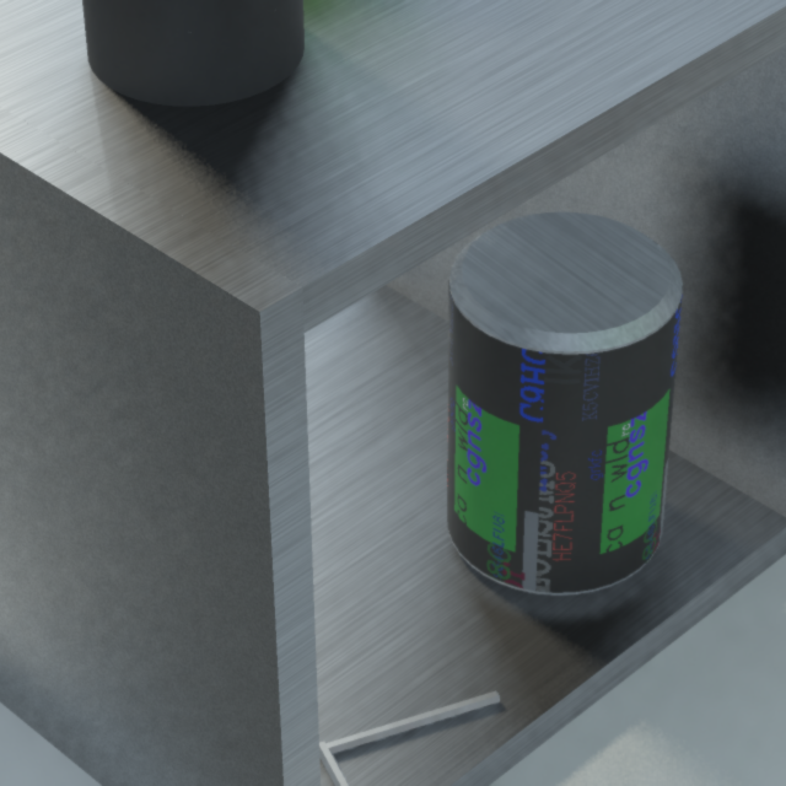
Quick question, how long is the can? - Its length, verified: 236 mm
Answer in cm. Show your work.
True span ≈ 23.6 cm (your figure)
So the length is 23.6 cm.
